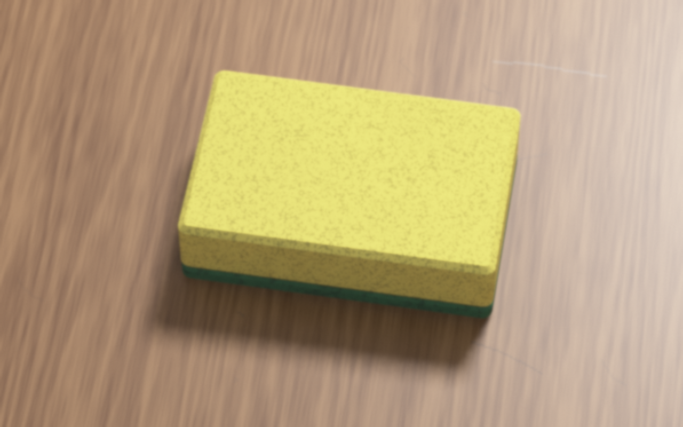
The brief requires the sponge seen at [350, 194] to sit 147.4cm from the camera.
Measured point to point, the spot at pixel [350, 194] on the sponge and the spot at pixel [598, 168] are 9.3cm apart.
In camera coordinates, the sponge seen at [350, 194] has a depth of 91cm.
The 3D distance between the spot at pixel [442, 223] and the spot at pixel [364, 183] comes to 2.9cm.
